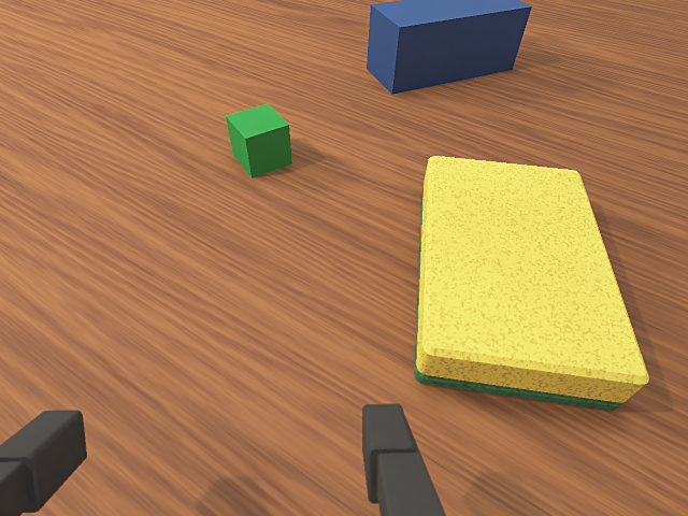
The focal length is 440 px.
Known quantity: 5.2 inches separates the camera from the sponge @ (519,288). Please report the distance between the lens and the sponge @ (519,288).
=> It's 5.2 inches away.
